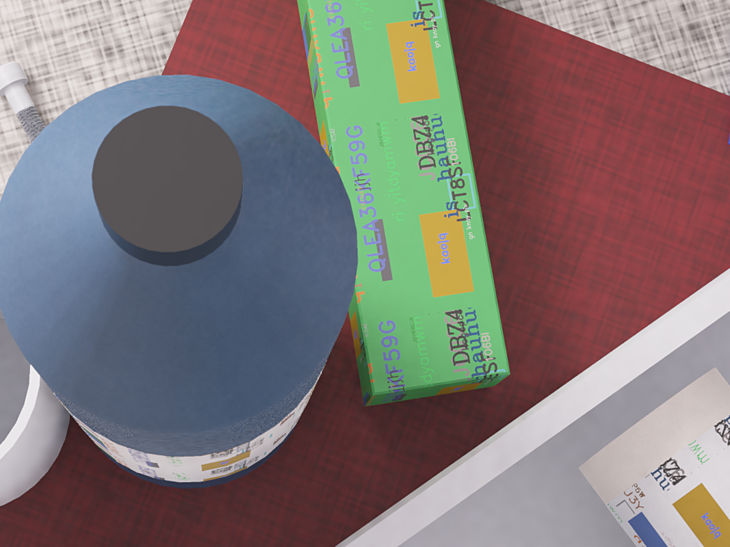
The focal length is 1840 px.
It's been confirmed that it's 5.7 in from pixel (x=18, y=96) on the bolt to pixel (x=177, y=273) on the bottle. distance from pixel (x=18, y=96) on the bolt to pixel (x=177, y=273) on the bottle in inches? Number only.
5.7
